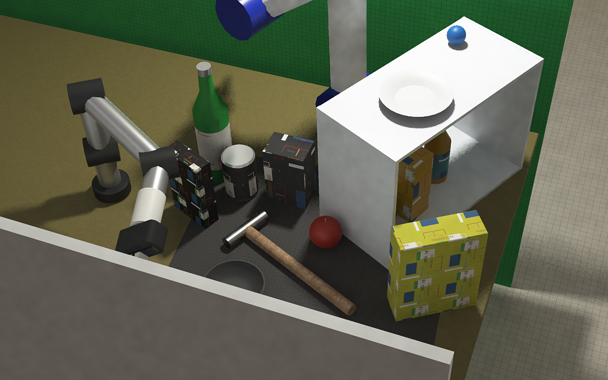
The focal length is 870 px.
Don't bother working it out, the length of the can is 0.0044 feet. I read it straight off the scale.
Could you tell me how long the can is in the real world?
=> About 0.4 feet, going by the photo. Is 0.0044 feet a typo?
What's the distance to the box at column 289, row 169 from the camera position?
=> 6 feet.
